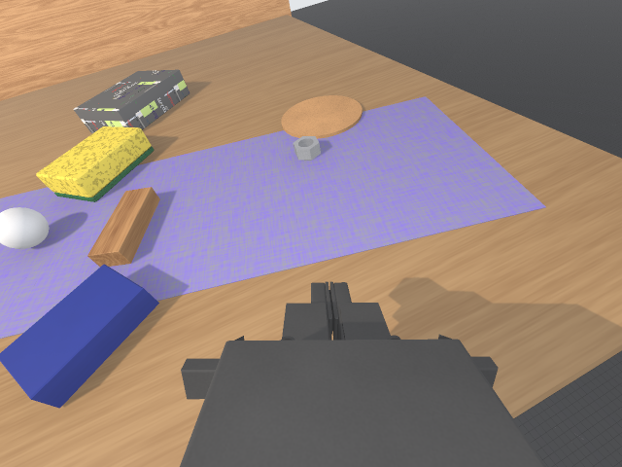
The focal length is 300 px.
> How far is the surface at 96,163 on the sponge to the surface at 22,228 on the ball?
About 9.4 cm, straight-line.
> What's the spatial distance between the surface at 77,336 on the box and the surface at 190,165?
Somewhere around 21.8 cm.
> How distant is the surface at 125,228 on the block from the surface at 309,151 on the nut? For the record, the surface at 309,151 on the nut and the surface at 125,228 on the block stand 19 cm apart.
Straight line: 19 cm.
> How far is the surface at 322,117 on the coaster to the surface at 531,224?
Straight line: 25.6 cm.
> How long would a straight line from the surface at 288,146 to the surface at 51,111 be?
Straight line: 54 cm.
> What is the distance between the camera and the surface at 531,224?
The depth is 22.3 cm.
